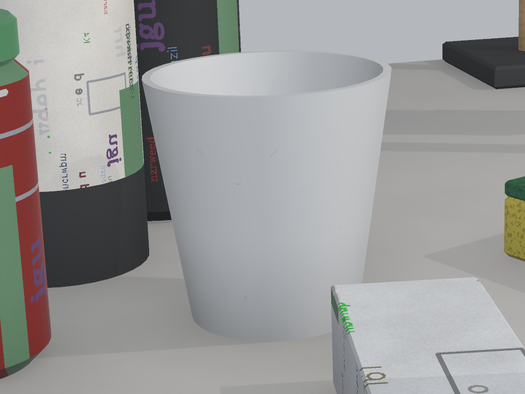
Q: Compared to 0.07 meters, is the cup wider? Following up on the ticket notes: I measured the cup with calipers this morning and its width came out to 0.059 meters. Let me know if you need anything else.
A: Nope.
